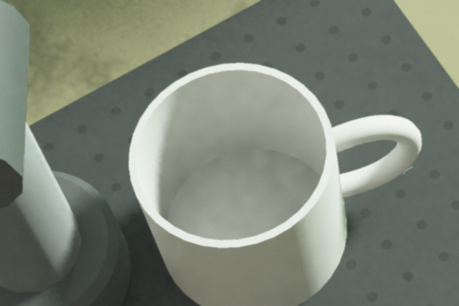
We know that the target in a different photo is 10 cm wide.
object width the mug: 10.5 cm
